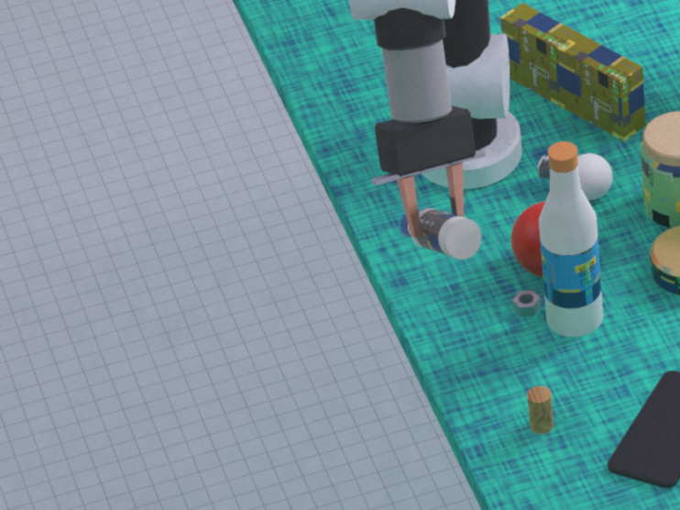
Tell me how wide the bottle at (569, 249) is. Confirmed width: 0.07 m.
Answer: 0.07 m.
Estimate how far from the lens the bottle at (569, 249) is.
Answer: 4.62 m.
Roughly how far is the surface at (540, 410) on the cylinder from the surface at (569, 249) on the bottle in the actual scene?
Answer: 0.21 m.
